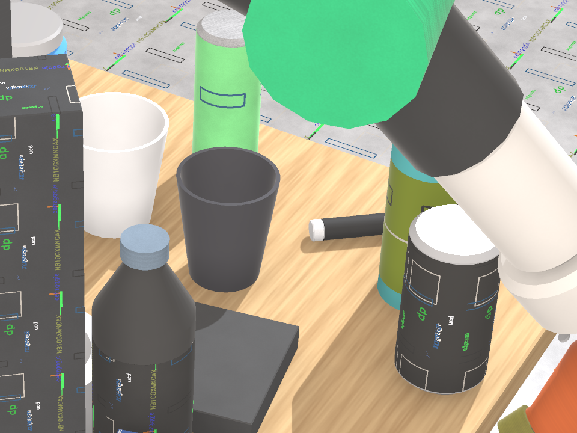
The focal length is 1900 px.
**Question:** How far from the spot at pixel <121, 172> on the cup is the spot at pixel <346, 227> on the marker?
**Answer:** Roughly 181 mm.

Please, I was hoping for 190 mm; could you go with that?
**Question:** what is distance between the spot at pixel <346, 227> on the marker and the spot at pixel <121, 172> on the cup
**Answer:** I'd say 181 mm.

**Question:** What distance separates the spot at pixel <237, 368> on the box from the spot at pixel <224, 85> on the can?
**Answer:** That's roughly 260 mm.

